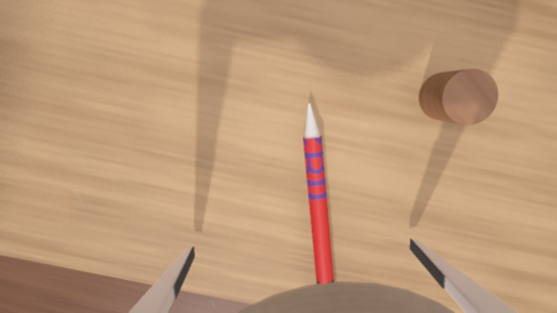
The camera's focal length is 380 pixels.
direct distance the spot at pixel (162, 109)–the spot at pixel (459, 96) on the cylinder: 105 mm
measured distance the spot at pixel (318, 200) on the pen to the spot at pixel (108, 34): 99 mm
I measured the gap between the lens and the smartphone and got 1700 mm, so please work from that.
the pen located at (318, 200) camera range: 143 mm
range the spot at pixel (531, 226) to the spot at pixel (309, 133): 99 mm
